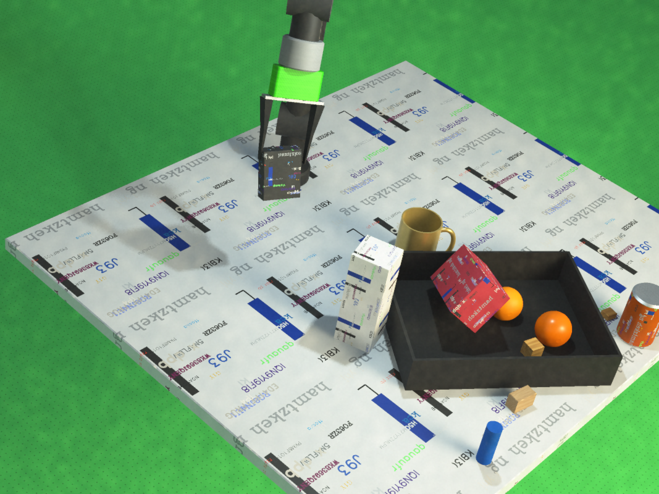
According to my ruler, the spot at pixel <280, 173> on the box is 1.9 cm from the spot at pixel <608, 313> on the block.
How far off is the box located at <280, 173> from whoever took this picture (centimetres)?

217 cm from the camera.

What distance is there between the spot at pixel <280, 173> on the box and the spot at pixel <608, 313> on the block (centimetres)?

I think there's been a mix-up: it looks like 73 cm, not 1.9 cm.

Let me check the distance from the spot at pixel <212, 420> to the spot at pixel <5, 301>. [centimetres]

Roughly 129 cm.

